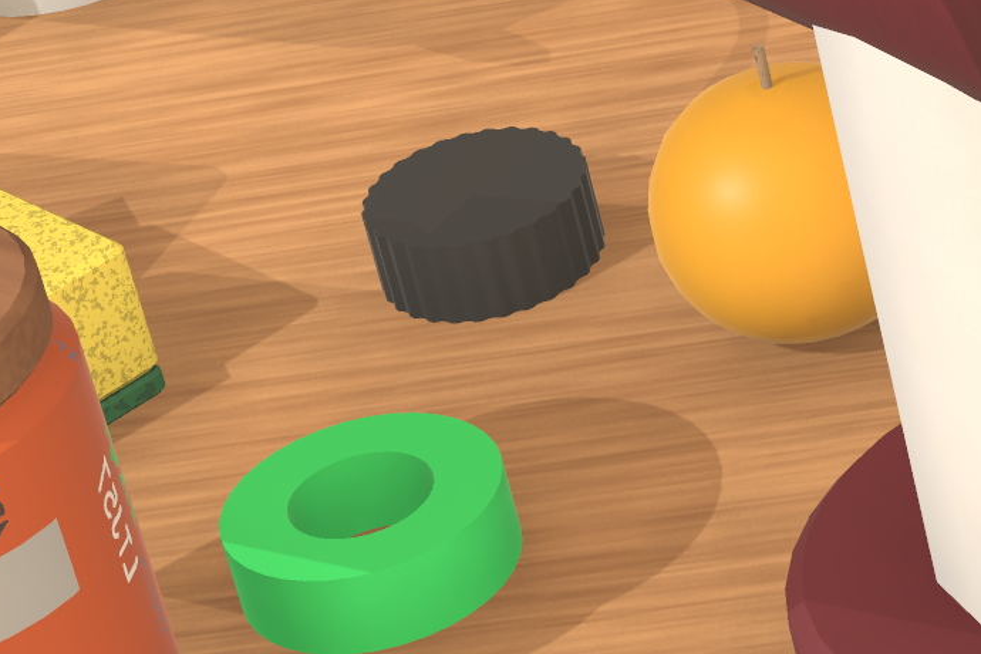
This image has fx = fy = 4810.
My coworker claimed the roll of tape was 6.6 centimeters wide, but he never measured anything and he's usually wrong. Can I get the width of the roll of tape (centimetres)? 6.1
